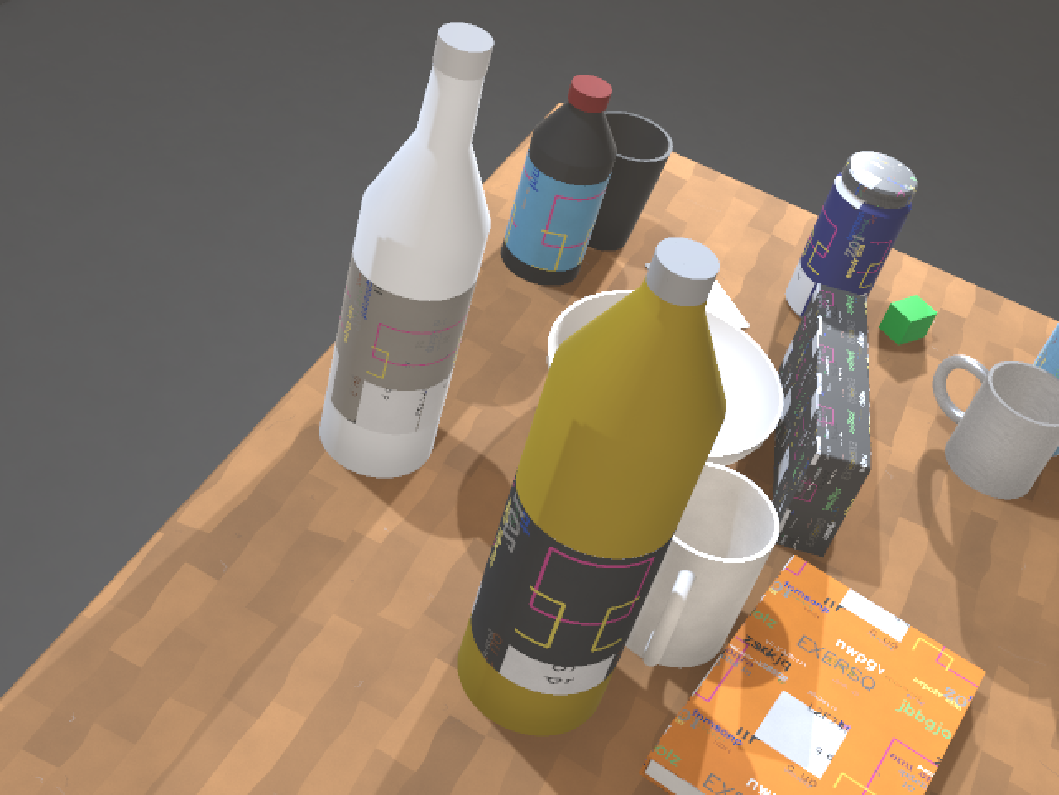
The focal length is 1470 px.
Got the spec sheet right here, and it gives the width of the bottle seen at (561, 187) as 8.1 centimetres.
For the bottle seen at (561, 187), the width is 8.1 centimetres.
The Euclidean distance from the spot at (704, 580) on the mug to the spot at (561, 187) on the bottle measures 46.7 centimetres.
